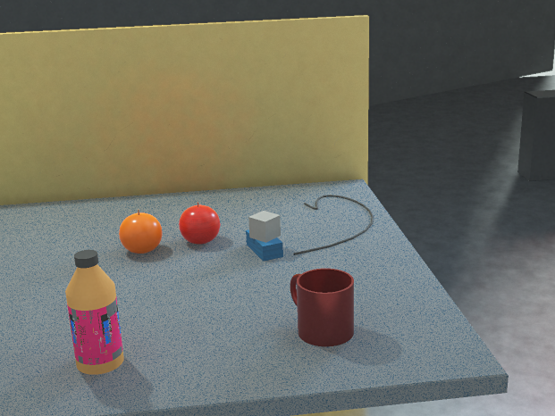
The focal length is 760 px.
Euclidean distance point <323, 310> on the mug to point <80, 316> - 32.5 cm
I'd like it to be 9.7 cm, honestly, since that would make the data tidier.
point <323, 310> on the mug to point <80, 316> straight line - 32.5 cm
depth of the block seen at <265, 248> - 133.2 cm
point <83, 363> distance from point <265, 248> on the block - 42.2 cm
